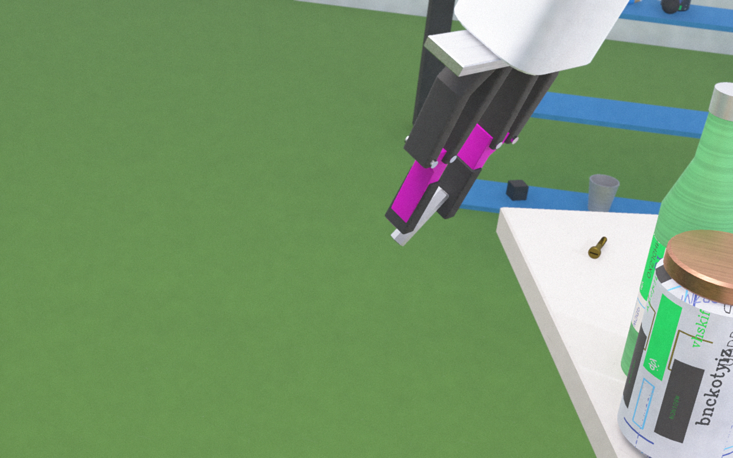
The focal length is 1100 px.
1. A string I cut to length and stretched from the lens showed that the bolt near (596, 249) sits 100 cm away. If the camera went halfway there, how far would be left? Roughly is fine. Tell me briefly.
That would be 50 cm.
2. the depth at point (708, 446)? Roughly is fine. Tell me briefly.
The camera is 73 cm from point (708, 446).
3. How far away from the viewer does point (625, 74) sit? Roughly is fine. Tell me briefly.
The depth is 375 cm.
